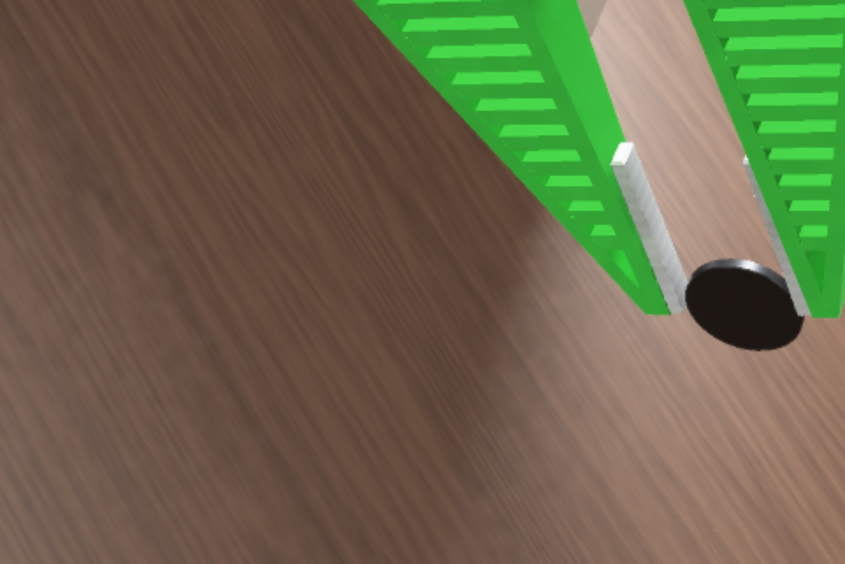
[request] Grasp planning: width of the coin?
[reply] approx. 1.9 cm
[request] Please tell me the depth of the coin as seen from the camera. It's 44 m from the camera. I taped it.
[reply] About 43.5 cm, going by the photo. Is 44 m a typo?
